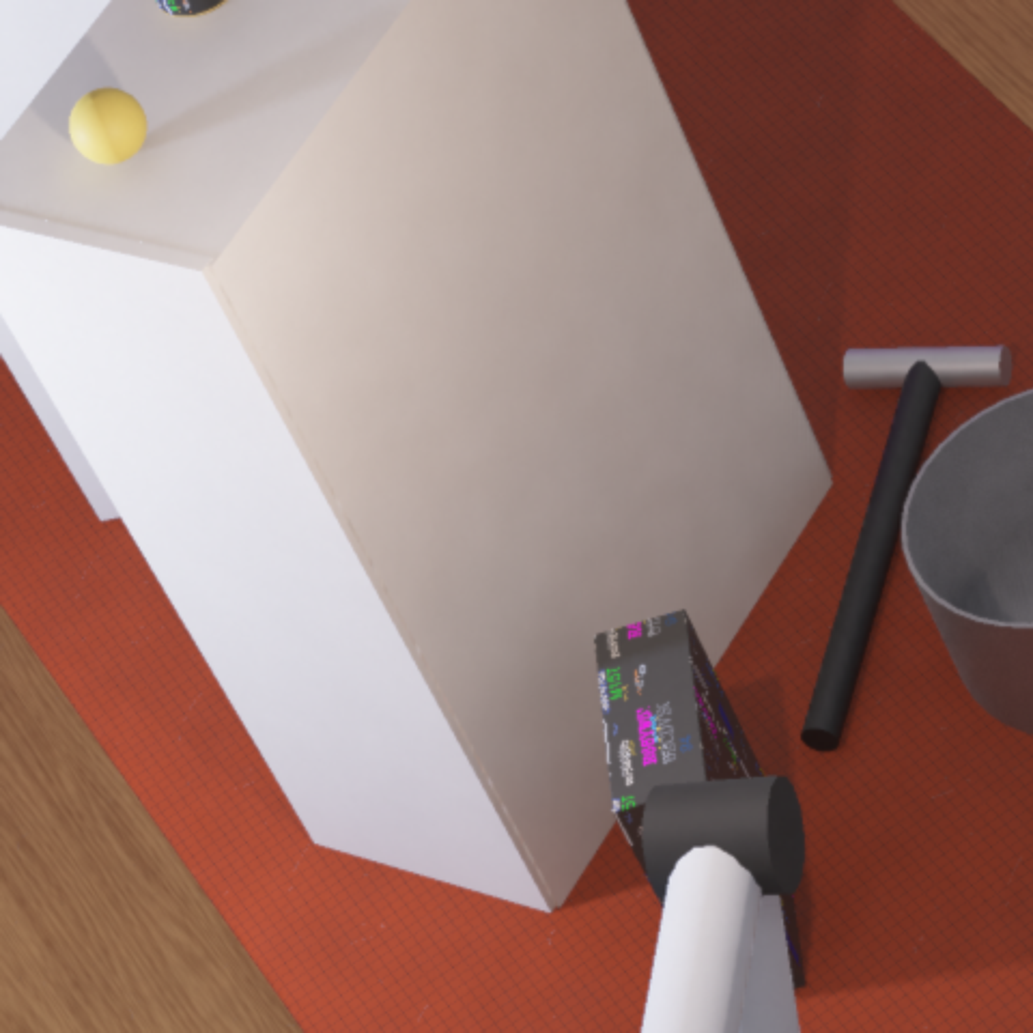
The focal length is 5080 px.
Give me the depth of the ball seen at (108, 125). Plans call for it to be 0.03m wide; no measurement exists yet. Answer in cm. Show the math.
Real span ≈ 4.1 cm
Endpoints: (69, 125), (145, 125)
Apparent span = 145 - 69 = 76 px
Depth = focal length * real span / apparent span = 5080 * 4.1 / 76 = 274.1 cm
